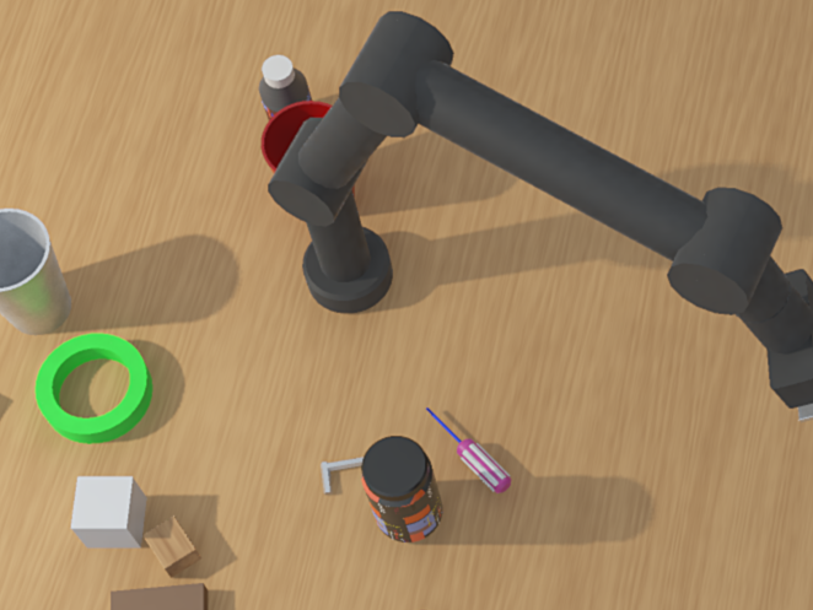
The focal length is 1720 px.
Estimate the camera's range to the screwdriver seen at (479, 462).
Looks like 1.62 meters.

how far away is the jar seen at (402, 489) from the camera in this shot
Estimated at 1.51 meters.

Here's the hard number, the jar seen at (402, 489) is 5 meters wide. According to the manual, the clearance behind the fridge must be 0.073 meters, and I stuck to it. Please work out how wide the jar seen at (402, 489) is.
That 5 meters doesn't fit this picture. I'd estimate 0.06 meters.

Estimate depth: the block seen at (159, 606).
1.58 meters or so.

